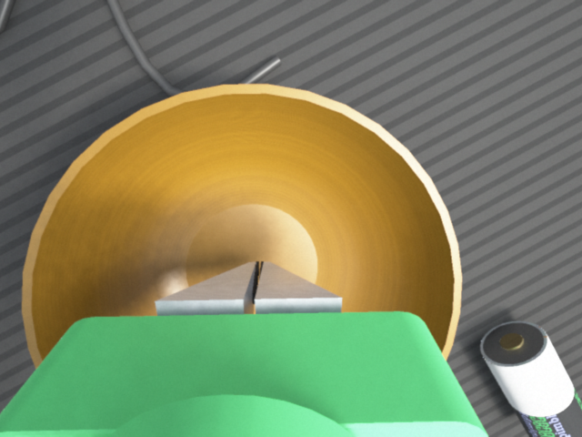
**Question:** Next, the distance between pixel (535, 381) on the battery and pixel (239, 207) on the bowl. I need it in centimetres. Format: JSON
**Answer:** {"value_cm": 16.9}

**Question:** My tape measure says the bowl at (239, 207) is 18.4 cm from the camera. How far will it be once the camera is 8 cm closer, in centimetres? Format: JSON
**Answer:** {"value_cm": 10.4}

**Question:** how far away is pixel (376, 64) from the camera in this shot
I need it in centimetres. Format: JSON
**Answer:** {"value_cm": 18.4}

